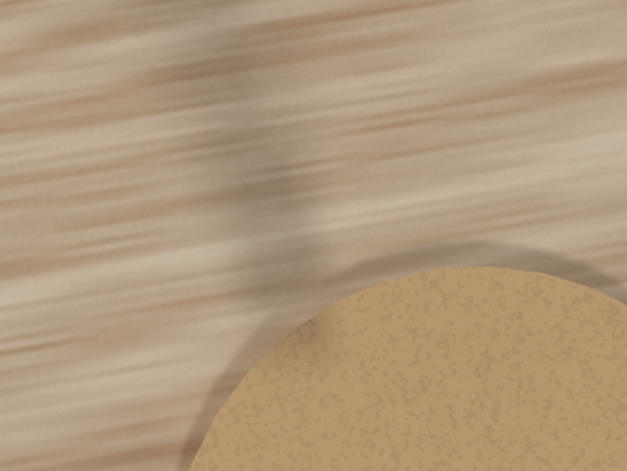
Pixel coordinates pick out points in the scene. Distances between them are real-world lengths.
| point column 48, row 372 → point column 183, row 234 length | 3.1cm |
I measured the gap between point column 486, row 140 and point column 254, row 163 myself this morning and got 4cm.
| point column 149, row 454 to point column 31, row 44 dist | 7.2cm |
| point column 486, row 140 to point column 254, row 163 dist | 4cm |
